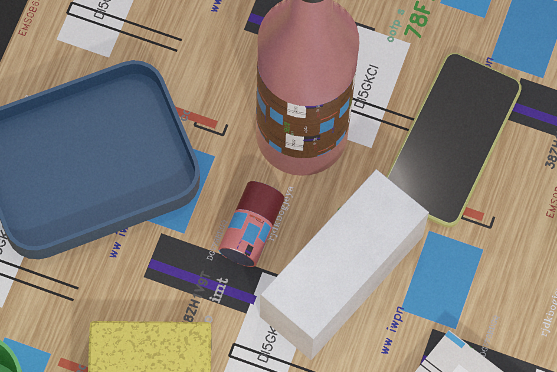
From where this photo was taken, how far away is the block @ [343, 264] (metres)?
1.68

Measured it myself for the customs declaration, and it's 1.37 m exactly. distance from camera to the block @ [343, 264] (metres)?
1.37

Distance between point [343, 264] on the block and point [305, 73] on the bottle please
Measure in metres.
0.14

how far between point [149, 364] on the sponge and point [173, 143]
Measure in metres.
0.16

